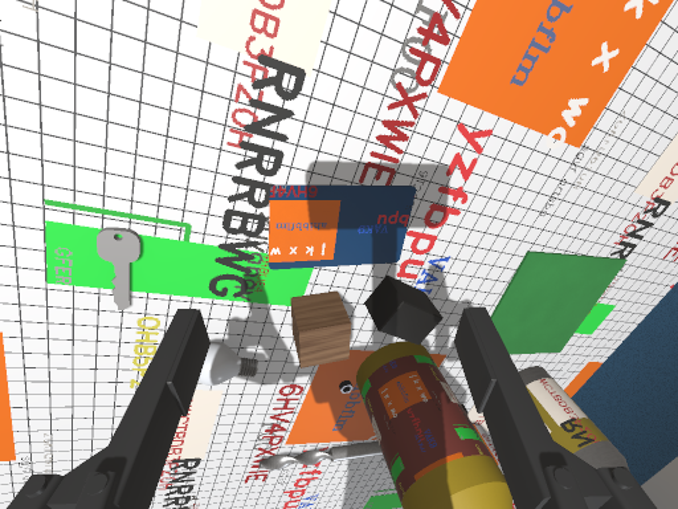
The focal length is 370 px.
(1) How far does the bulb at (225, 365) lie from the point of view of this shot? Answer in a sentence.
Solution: The camera sees the bulb at (225, 365) at a depth of 0.226 meters.
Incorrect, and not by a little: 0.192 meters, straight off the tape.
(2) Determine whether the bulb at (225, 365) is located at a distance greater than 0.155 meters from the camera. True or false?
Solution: true
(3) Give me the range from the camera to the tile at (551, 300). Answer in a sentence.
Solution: The tile at (551, 300) is at a depth of 0.265 meters.
